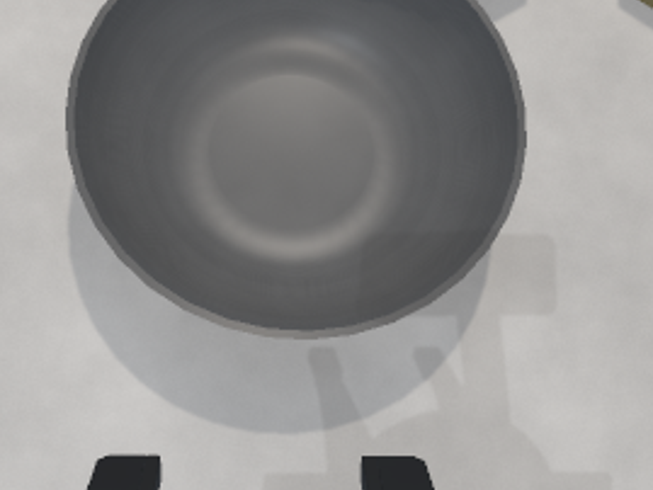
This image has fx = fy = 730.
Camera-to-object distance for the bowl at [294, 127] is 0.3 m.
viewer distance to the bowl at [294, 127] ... 0.3 m
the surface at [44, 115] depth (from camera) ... 0.29 m
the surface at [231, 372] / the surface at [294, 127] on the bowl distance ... 0.1 m
